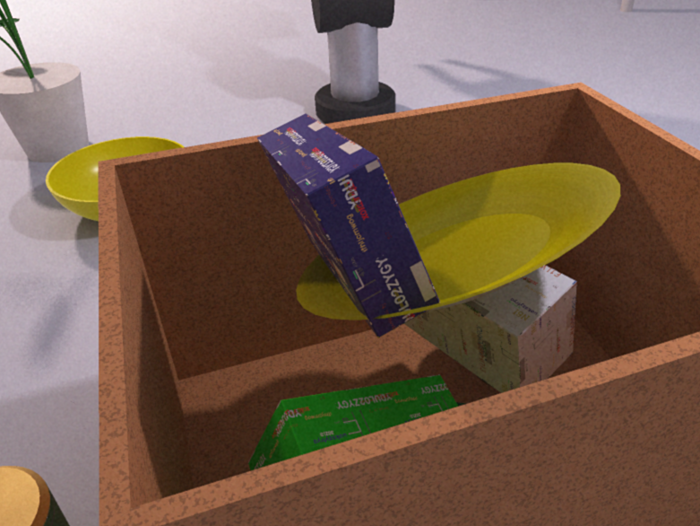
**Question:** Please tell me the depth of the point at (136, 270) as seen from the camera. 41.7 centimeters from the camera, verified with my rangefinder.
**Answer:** 41.7 centimeters

